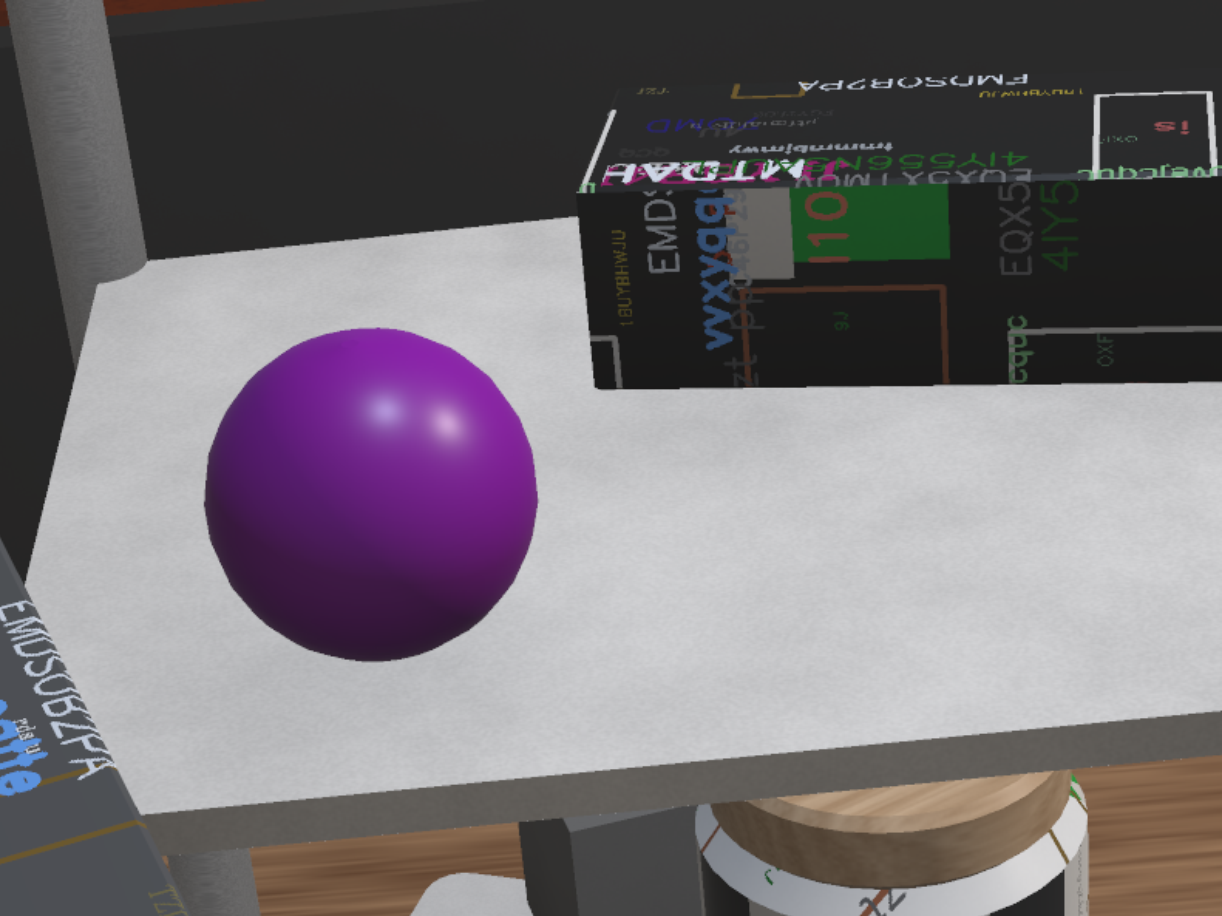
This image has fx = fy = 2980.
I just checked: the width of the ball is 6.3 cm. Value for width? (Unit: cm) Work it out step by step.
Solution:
True size ≈ 6.3 cm (as stated)
Answer: 6.3 cm
